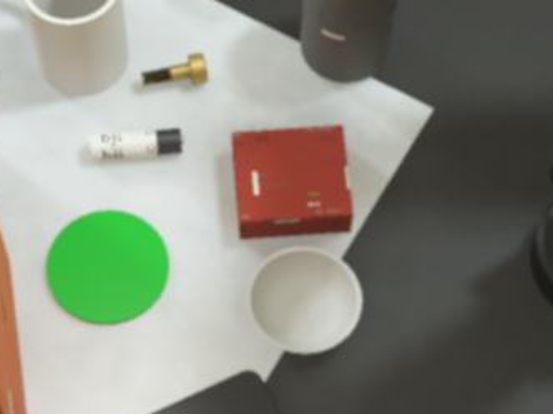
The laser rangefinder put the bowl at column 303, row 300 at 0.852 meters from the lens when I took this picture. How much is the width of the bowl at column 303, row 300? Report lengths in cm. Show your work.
Depth ≈ 85.2 cm (as stated)
Edges: (246, 299), (361, 299)
Size in pixels = 361 − 246 = 115 px
Focal length ≈ 1570 px
True size = depth × size in pixels / focal length = 85.2 × 115 / 1570 = 6.2 cm
